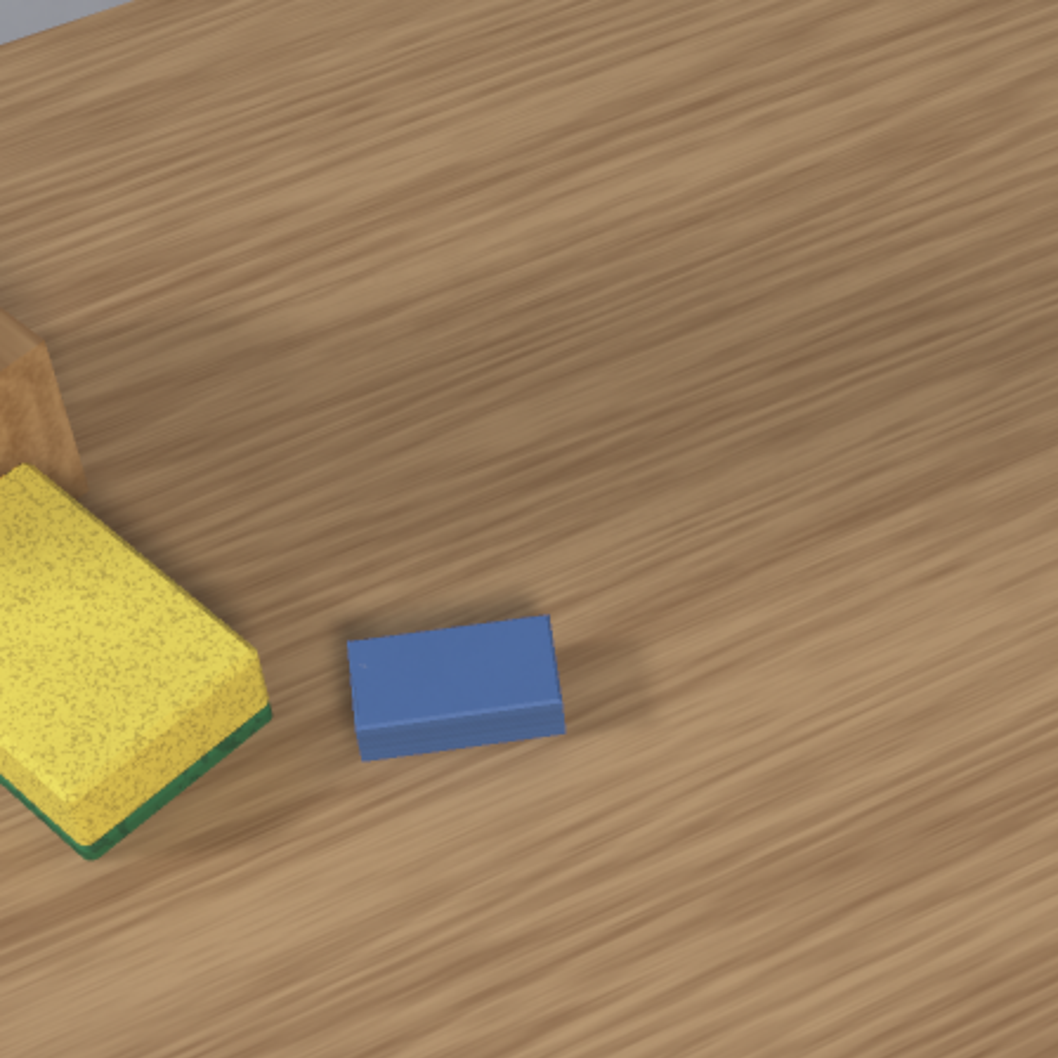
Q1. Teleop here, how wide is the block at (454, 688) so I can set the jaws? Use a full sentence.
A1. The true width of the block at (454, 688) is 0.03m.

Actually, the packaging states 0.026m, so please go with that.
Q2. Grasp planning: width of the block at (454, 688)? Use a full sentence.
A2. In reality, the block at (454, 688) is 0.026m wide.

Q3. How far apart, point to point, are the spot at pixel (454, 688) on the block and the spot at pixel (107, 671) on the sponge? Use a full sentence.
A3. As the crow flies, the spot at pixel (454, 688) on the block to the spot at pixel (107, 671) on the sponge is 0.073m.

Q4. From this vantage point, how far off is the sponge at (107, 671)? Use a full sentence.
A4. The distance between the lens and the sponge at (107, 671) is 0.603m.

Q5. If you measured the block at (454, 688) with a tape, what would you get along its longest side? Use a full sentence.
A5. The longest visible dimension of the block at (454, 688) is 0.043m.

